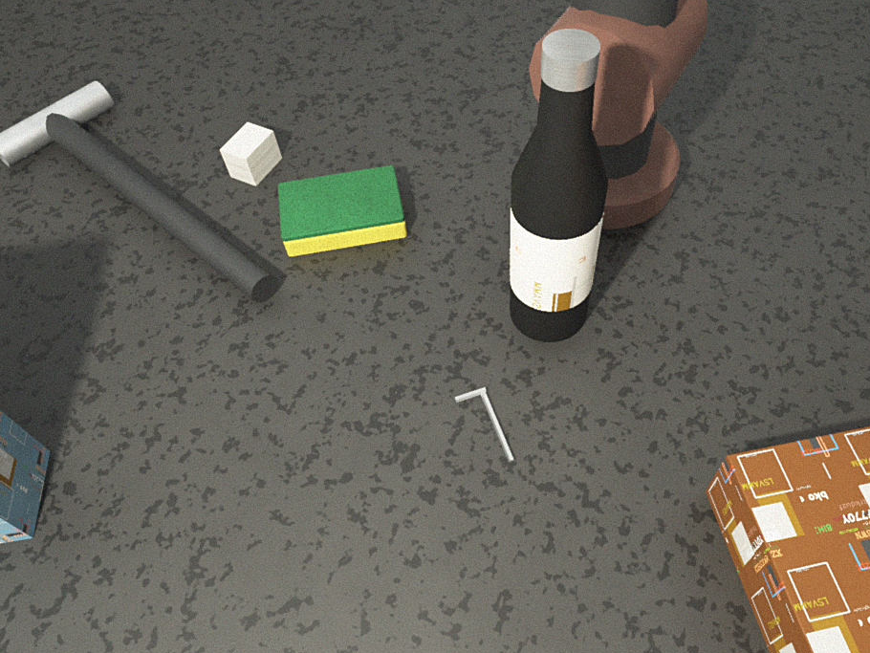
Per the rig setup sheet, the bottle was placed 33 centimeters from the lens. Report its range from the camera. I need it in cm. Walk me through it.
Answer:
Depth ≈ 33.0 cm (given)
There's nothing to calculate: the depth is 33.0 cm.
